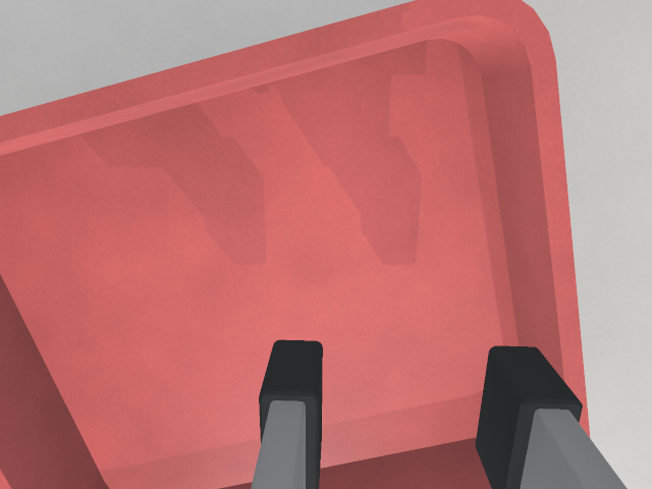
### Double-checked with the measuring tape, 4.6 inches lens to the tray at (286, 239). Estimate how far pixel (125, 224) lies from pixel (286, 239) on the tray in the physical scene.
1.7 inches

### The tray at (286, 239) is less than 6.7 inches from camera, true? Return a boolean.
true

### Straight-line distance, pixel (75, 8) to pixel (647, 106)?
5.5 inches

